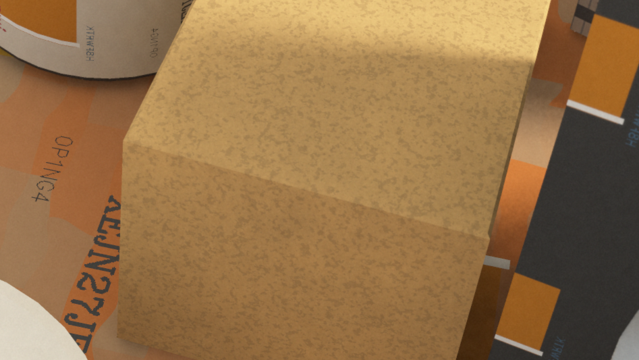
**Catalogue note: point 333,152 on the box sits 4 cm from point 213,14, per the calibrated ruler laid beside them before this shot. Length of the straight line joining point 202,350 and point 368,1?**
7 cm.

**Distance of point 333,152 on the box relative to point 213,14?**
4 cm.

